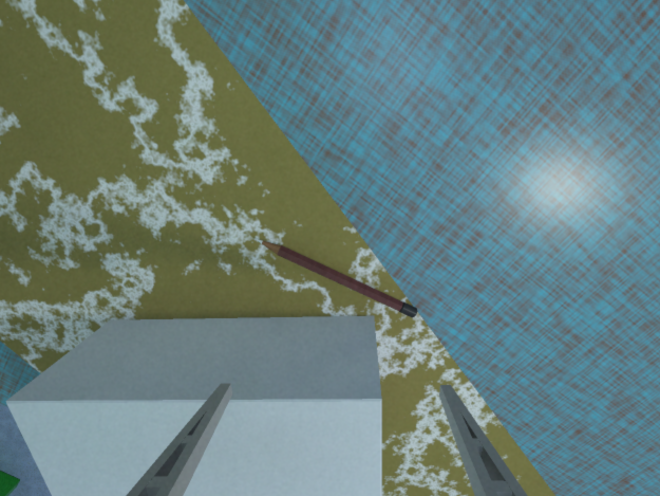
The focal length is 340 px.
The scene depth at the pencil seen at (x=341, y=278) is 221 mm.
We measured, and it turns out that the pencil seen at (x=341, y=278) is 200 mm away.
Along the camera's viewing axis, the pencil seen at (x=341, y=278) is 200 mm out.
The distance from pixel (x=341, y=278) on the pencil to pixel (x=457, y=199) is 79 mm.
